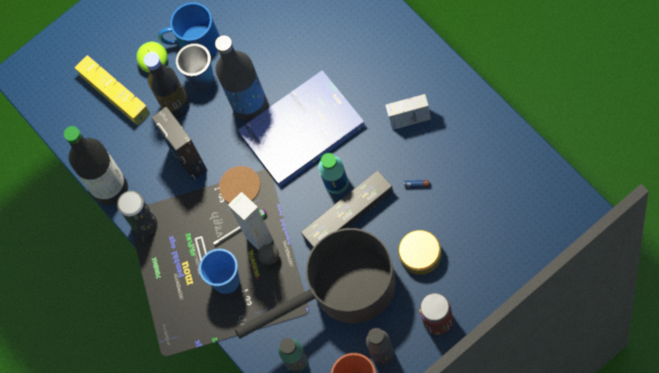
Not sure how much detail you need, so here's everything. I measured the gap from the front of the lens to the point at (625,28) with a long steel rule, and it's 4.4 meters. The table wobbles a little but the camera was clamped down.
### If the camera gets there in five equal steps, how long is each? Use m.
That would be 0.88 meters.

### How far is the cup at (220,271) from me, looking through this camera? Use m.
That's 3.38 meters.

